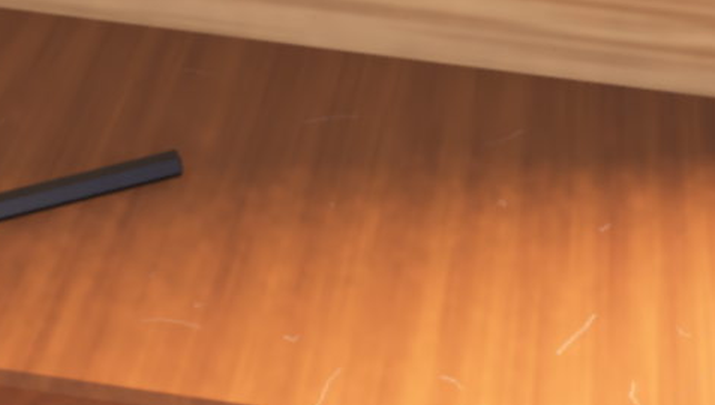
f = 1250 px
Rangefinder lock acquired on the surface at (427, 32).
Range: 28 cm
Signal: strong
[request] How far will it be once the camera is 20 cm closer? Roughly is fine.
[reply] 8 cm.
